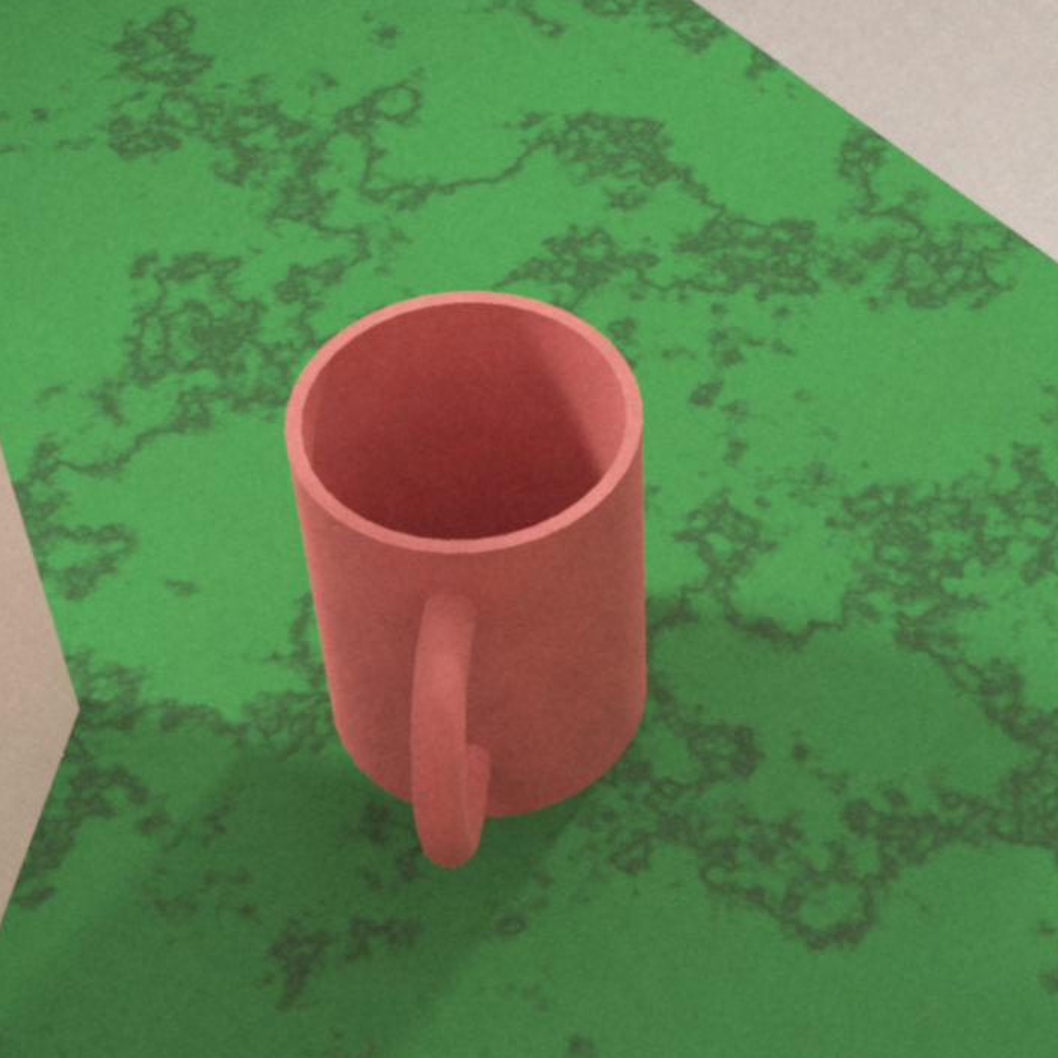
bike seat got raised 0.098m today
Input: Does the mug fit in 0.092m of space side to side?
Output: yes
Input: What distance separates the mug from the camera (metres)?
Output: 0.497
